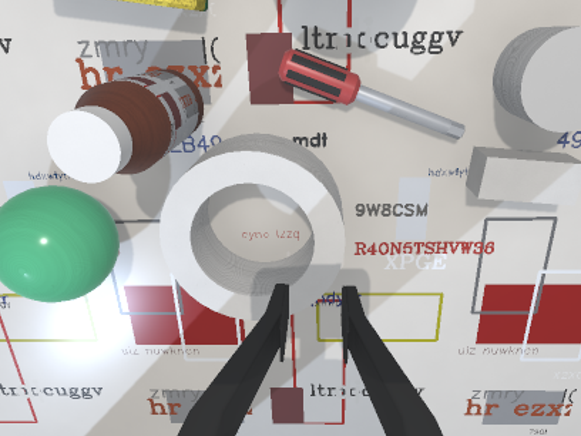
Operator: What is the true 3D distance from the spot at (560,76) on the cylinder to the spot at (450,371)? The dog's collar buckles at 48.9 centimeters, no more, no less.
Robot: About 23.8 centimeters.
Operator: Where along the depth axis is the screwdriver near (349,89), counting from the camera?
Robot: About 27.4 centimeters.
